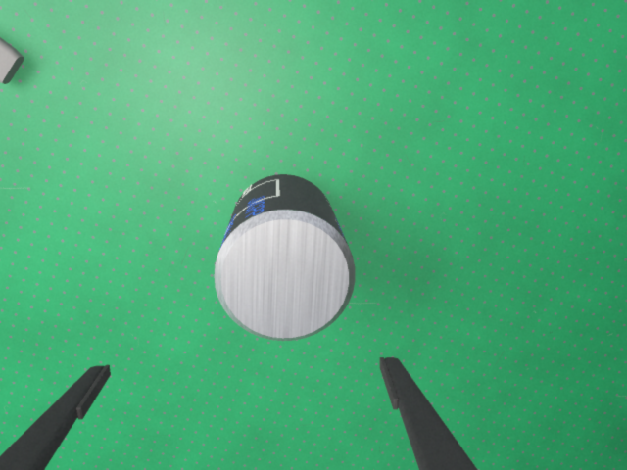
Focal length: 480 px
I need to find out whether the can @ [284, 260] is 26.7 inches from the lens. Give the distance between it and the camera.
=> 9.7 inches.
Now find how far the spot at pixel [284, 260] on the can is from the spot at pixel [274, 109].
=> 5.1 inches.
